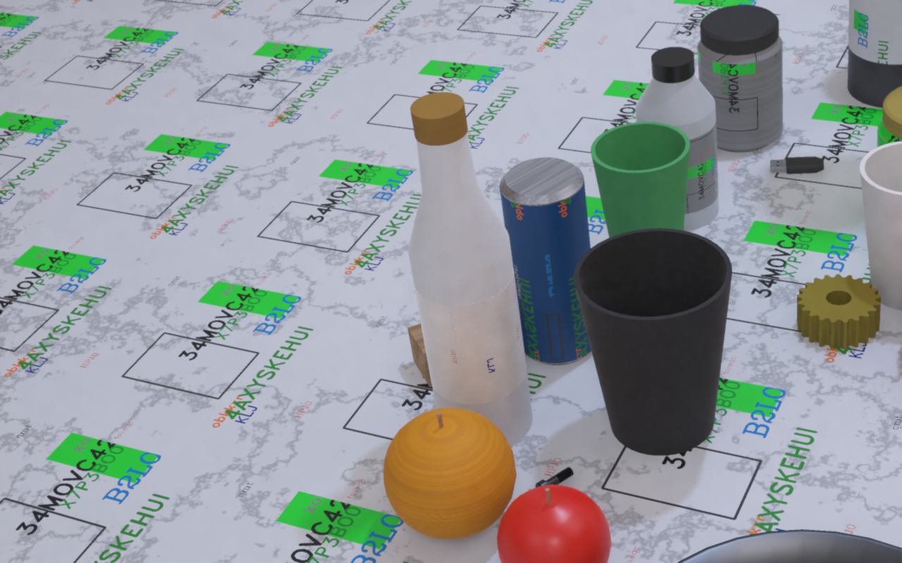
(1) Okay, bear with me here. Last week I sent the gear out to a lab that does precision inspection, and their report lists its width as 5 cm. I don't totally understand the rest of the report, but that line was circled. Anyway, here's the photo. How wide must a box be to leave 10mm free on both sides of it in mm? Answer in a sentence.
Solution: That would be 70mm.
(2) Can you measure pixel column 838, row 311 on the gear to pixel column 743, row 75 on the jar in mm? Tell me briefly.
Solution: Straight line: 237mm.
